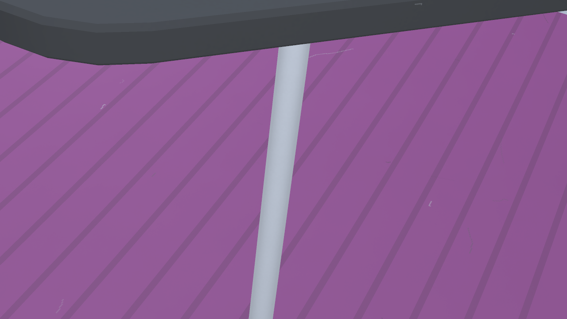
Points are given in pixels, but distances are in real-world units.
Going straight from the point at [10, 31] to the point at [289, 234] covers 391 mm.
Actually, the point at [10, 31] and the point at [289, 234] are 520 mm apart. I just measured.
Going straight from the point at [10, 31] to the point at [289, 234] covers 520 mm.
